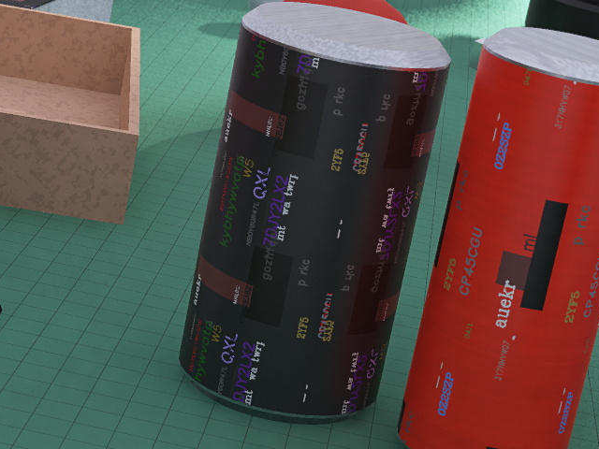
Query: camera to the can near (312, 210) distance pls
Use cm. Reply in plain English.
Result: Somewhere near 57.3 centimetres.
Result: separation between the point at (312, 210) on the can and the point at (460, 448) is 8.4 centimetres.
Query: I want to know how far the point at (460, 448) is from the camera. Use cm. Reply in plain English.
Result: 57.2 centimetres from the camera.
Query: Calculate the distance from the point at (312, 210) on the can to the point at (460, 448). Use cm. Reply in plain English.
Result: It's 8.4 centimetres.
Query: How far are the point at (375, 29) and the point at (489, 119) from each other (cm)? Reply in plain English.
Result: I get 6 centimetres.
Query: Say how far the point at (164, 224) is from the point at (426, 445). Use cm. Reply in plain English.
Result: It comes to 22.4 centimetres.
